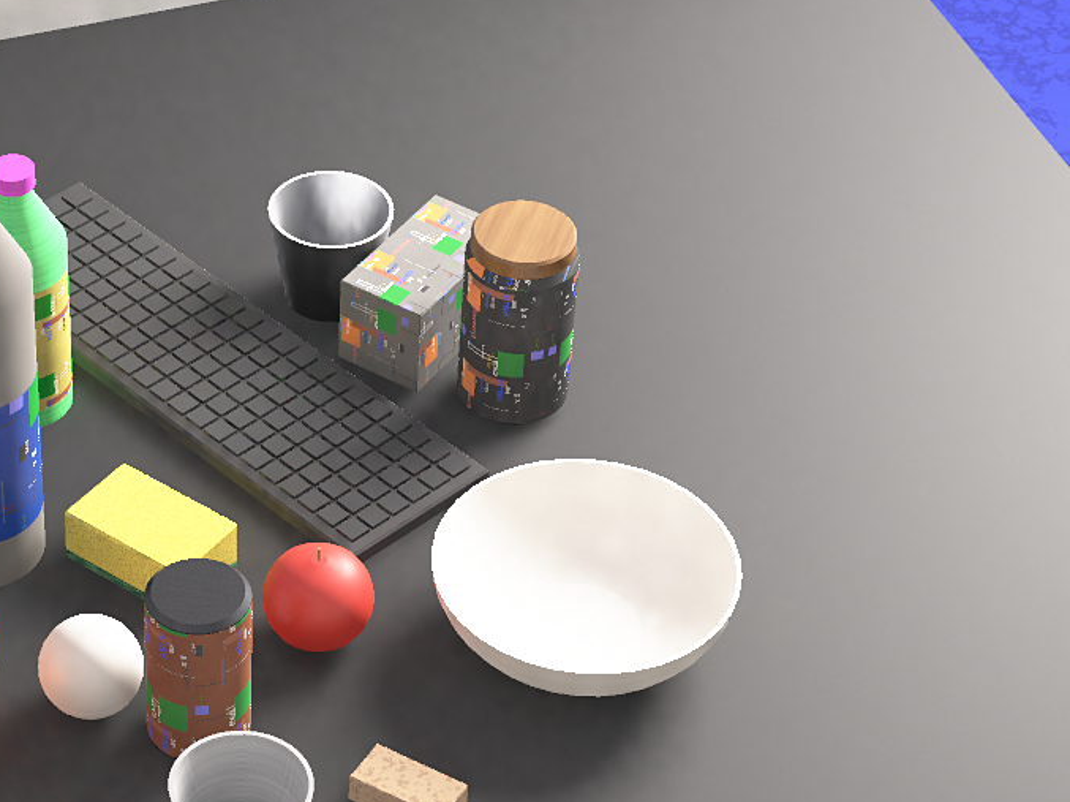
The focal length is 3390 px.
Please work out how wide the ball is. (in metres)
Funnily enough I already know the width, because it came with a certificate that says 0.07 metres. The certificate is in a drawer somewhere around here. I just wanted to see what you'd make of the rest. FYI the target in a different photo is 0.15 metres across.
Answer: 0.07 metres
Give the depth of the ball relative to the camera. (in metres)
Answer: around 2.26 metres
